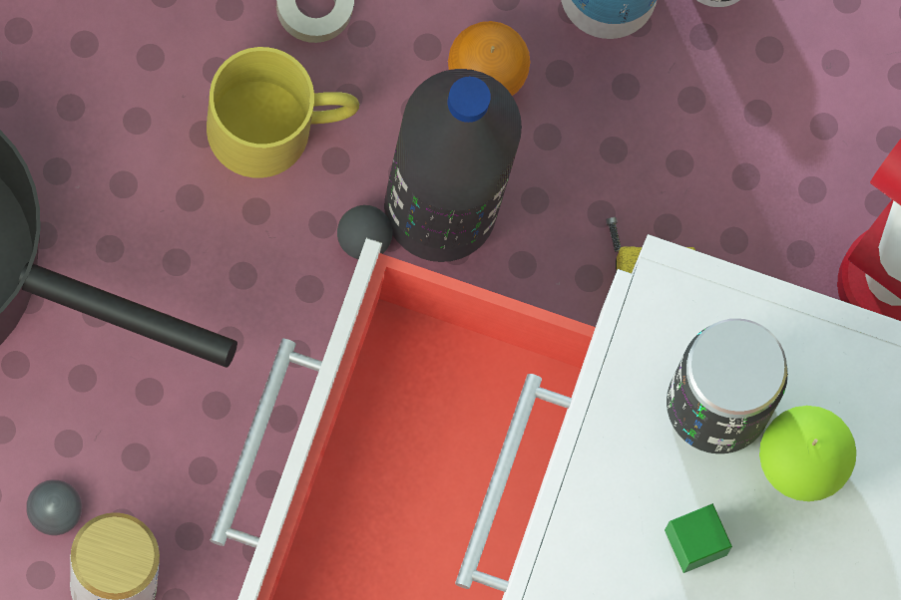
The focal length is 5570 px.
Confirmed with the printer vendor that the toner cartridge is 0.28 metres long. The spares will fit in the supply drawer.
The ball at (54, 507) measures 0.04 metres across.
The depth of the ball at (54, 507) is 4.22 metres.
